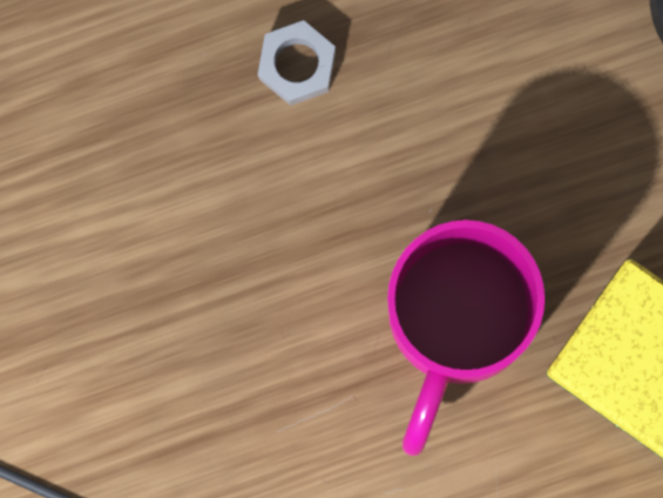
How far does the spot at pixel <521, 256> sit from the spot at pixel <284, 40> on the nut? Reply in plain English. Looks like 160 mm.
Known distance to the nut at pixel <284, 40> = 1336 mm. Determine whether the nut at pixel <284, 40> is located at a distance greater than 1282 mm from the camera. yes
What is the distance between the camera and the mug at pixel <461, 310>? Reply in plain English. That's 1338 mm.
